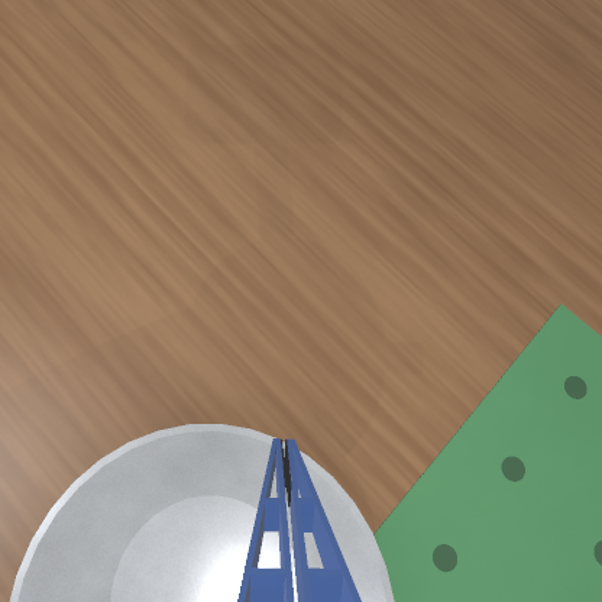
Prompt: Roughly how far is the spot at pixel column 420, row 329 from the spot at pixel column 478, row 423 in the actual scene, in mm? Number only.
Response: 51

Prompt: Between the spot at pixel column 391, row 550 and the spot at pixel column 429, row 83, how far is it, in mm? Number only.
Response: 245

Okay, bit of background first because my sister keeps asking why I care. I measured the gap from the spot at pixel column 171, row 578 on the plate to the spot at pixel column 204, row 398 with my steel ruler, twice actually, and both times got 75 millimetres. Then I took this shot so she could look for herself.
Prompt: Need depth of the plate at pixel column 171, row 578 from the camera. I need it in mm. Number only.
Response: 159

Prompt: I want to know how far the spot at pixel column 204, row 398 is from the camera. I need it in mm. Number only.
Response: 181

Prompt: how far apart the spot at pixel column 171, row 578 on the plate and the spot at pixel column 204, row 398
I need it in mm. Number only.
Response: 75

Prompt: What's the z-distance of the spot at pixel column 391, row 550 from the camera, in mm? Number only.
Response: 177

